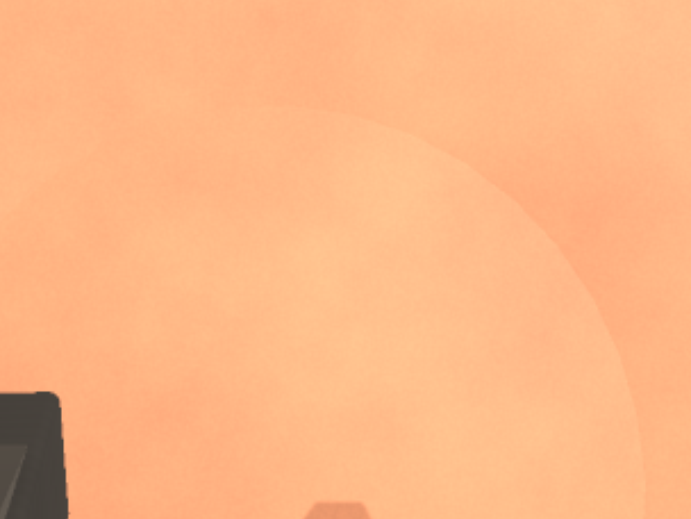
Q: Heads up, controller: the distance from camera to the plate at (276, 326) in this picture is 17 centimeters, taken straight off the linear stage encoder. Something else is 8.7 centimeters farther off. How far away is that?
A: 25.7 centimeters
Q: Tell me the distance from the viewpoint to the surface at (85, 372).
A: 16.2 centimeters
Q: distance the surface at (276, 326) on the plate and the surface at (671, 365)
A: 7.2 centimeters
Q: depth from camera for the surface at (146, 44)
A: 16.8 centimeters
